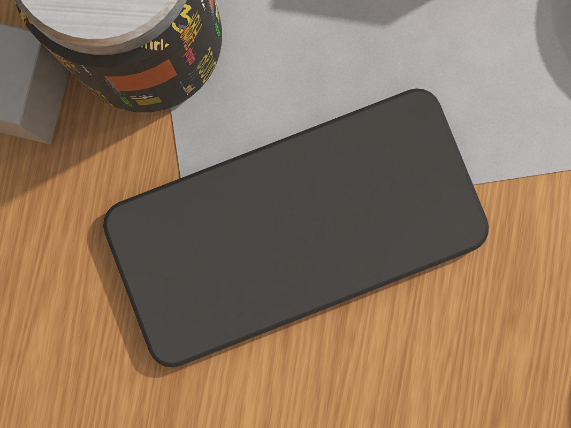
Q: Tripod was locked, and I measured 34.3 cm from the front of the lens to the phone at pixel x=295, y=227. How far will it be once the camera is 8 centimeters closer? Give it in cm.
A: 26.3 centimeters.
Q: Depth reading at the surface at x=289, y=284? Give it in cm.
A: 34.1 centimeters.
